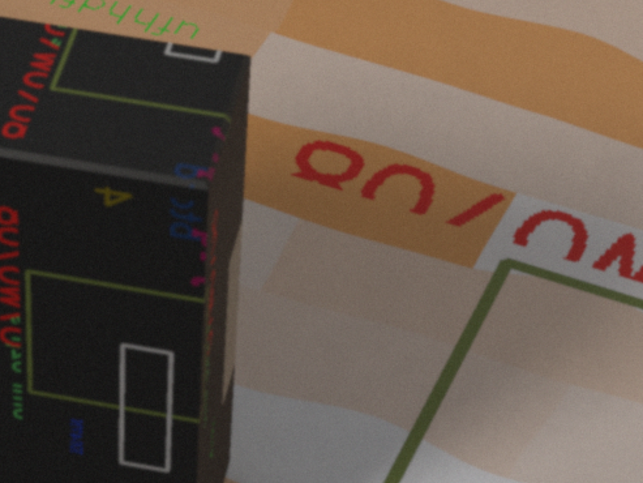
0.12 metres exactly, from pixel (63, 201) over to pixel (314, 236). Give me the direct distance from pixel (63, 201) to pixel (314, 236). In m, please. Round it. It comes to 0.12 metres.
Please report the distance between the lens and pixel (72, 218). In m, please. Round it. The camera is 0.38 metres from pixel (72, 218).
